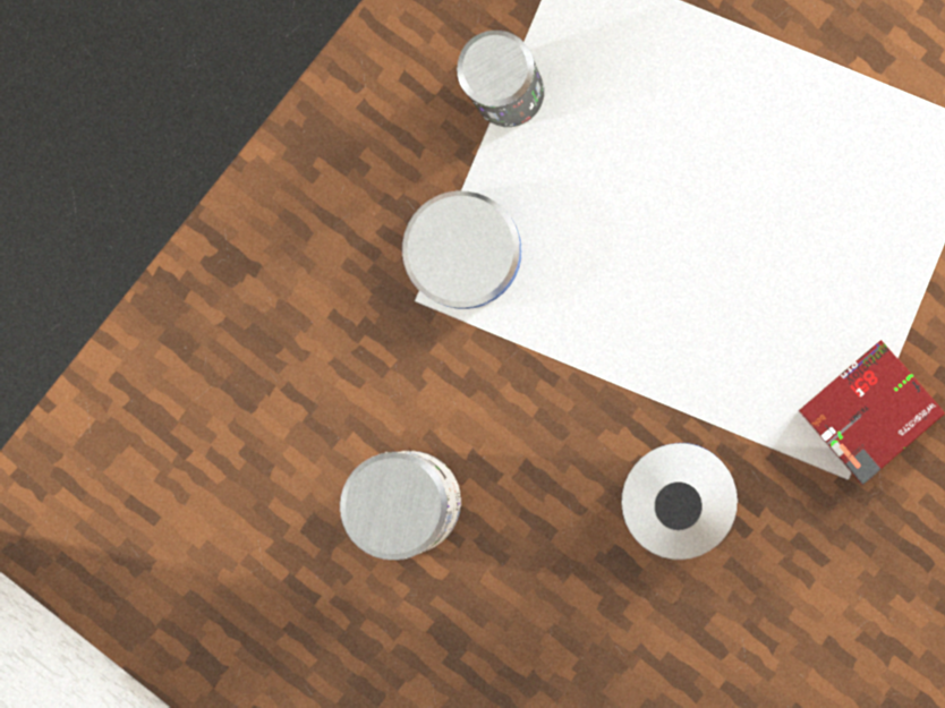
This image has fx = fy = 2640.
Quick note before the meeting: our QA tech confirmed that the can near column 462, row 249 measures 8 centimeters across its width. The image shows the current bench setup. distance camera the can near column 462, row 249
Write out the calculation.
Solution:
True size = 8.0 cm (as stated)
Opposite edges: (420, 291), (503, 209)
Size in the image = √((503 − 420)² + (291 − 209)²) = 117 px
Depth = focal length × true size ÷ size in the image = 2640 × 8.0 ÷ 117 = 180.5 cm
